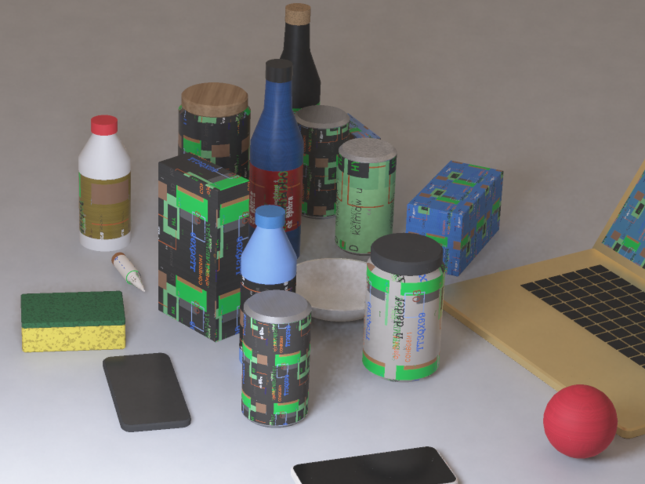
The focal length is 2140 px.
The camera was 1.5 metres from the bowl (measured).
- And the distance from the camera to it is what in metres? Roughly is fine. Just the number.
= 1.5
